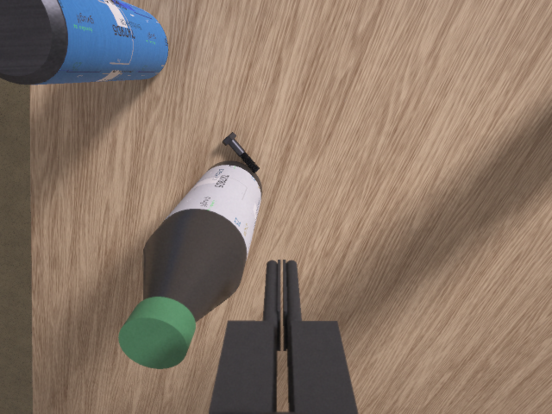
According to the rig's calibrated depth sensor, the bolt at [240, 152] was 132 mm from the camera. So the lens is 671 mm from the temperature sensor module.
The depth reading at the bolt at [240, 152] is 132 mm.
